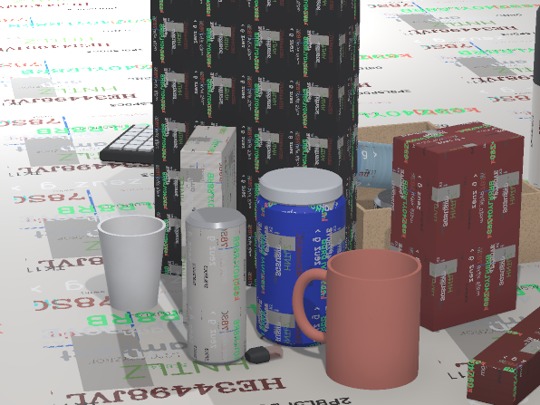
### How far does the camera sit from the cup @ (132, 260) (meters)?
1.62 m

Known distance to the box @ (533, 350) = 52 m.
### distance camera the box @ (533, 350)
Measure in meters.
It looks closer to 1.46 m, so I'd double-check that 52 m.

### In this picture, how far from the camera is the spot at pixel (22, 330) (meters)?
1.6 m

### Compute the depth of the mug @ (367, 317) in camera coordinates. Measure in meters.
1.45 m

